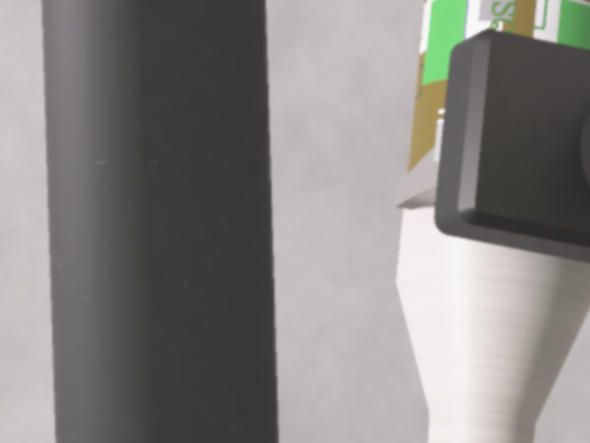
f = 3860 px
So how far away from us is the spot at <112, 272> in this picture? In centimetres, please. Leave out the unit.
76
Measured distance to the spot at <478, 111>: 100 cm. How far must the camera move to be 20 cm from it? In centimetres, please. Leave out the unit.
80
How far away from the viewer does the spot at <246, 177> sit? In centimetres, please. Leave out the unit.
72
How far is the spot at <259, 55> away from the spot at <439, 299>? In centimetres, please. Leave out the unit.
35
